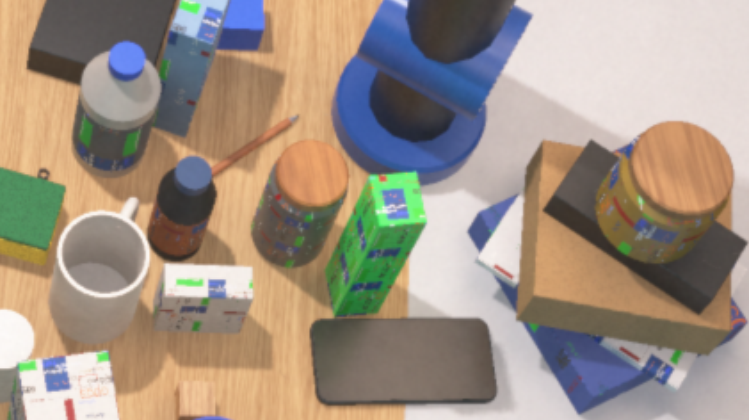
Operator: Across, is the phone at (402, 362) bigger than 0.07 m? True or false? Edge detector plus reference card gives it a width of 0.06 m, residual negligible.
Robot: false
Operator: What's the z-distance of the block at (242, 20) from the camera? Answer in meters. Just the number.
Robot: 1.66
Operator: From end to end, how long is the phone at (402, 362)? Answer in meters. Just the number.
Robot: 0.13
